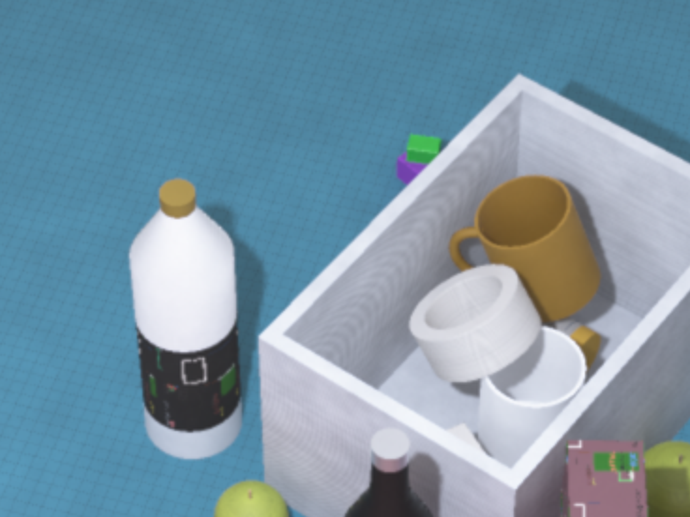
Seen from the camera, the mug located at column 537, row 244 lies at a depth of 2.47 m.
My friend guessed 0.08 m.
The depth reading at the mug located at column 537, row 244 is 2.47 m.
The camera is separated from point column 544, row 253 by 2.48 m.
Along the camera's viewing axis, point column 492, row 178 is 2.56 m out.
